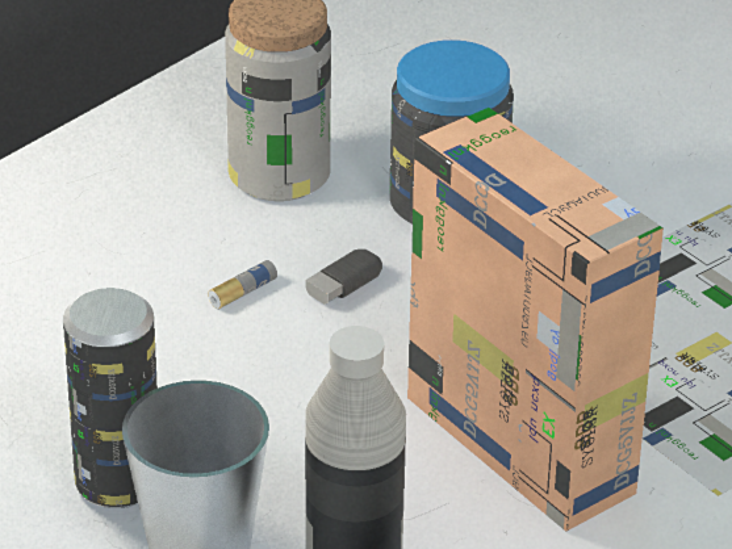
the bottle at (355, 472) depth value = 4.6 ft
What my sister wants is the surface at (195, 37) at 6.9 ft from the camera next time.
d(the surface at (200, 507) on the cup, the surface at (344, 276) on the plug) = 1 ft
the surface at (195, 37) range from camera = 6.8 ft
